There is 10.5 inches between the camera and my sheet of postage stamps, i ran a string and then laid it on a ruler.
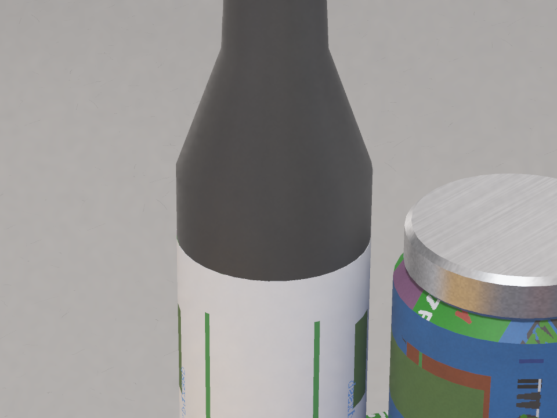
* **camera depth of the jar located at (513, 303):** 26.9 inches
